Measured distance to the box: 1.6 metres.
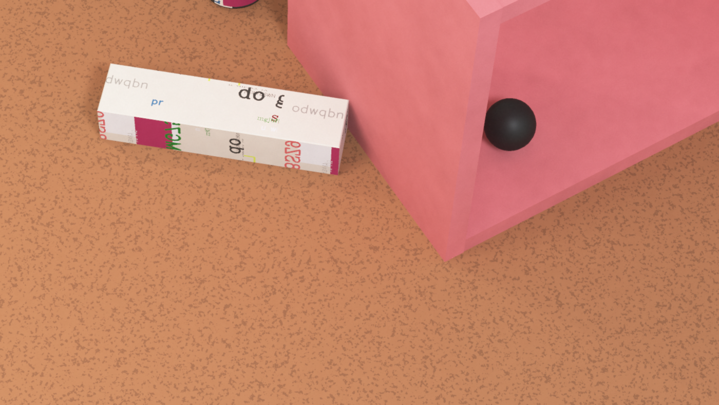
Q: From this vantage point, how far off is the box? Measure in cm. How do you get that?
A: Distance from the camera = 160.0 cm (given)
No estimate is needed, so the answer is 160.0 cm.
